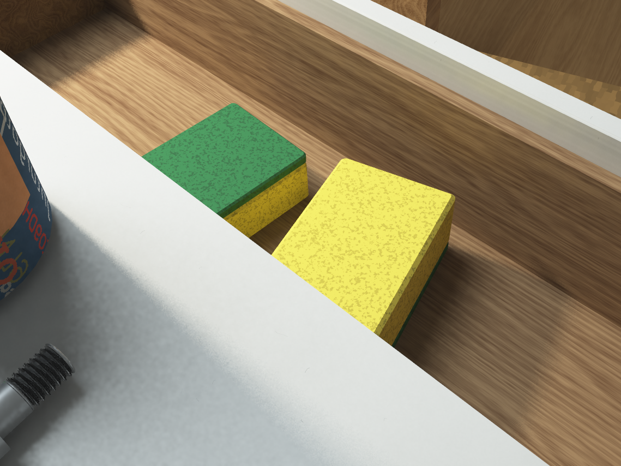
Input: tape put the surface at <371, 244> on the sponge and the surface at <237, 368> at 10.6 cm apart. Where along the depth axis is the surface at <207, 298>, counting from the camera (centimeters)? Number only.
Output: 19.8
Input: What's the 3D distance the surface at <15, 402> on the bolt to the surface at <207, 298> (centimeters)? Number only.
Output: 5.4
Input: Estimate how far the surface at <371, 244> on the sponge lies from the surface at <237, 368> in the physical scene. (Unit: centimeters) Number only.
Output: 10.6
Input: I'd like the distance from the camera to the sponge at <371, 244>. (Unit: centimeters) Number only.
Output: 27.7
